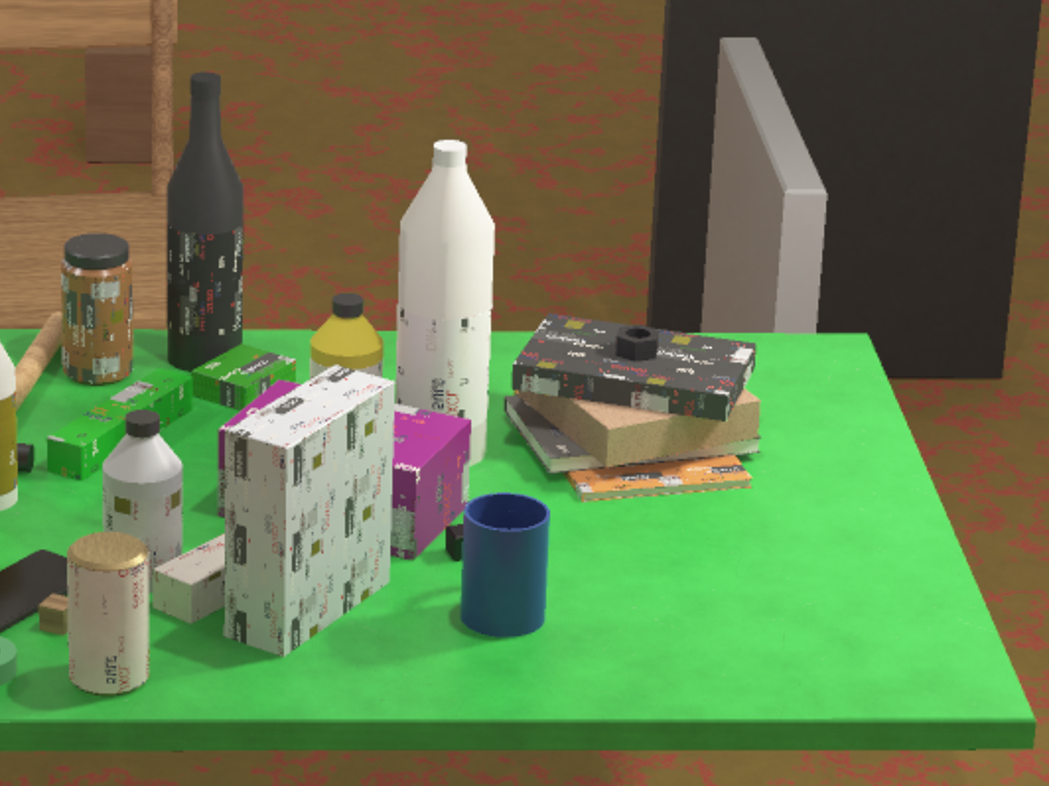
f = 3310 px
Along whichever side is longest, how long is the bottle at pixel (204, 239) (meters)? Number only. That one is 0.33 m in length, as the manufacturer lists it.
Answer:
0.33
